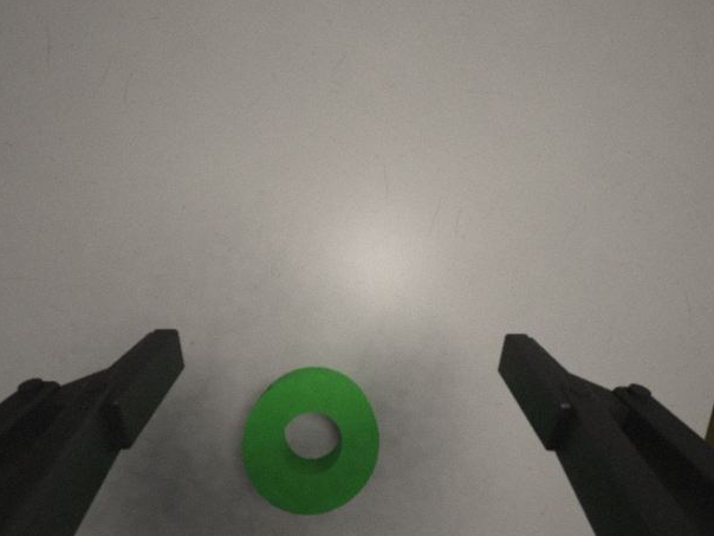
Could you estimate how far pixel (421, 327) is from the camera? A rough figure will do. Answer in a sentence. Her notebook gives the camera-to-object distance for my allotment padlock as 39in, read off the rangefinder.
I'd say 8in.
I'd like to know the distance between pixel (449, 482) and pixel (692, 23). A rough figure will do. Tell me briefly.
About 14in.
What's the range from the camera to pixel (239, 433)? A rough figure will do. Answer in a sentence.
Its depth is about 8in.
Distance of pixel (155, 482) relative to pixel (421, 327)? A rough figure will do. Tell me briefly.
Approximately 7in.
